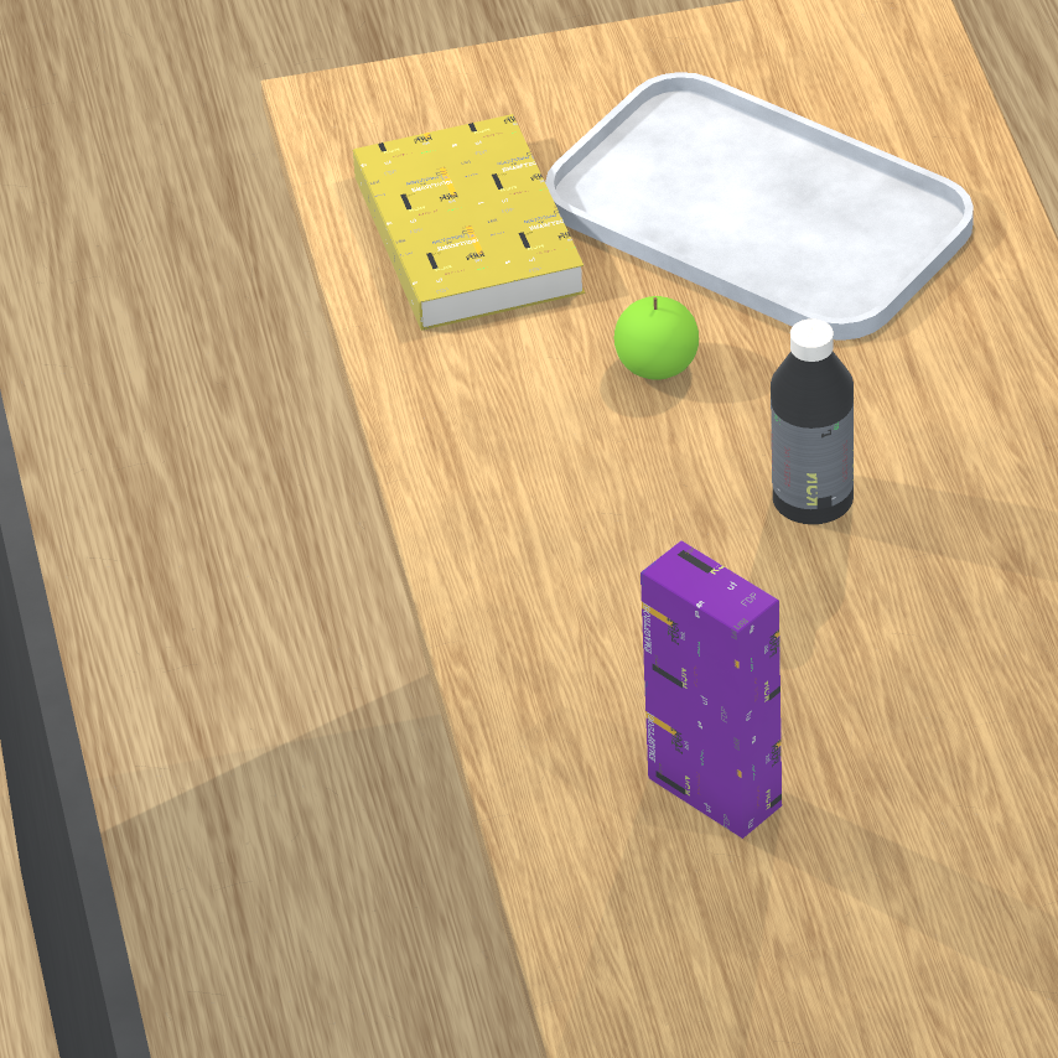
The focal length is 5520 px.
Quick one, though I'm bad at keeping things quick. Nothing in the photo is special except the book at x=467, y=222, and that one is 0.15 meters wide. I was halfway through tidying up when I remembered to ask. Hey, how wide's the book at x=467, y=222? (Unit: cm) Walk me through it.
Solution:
Real size ≈ 15.0 cm (as stated)
Answer: 15.0 cm
